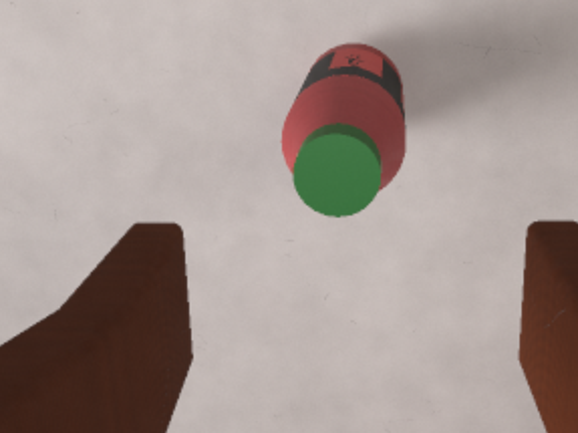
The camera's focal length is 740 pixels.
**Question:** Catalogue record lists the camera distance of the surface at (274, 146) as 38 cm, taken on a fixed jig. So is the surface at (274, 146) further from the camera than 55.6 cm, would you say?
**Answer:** no

